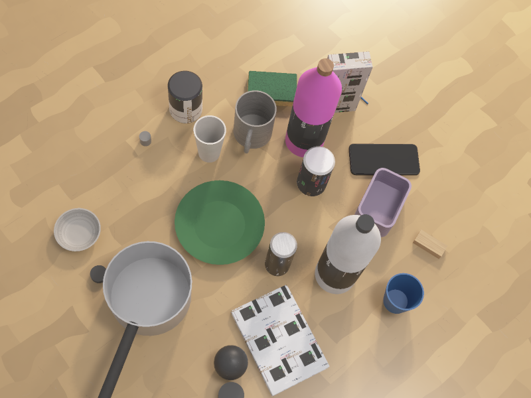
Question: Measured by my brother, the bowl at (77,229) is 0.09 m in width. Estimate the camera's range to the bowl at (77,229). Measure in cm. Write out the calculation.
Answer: Actual size ≈ 9.0 cm (your figure)
Edges: (54, 229), (100, 229)
Apparent size = 100 − 54 = 46 px
Focal length ≈ 740 px
Depth = focal length × actual size ÷ apparent size = 740 × 9.0 ÷ 46 = 144.8 cm
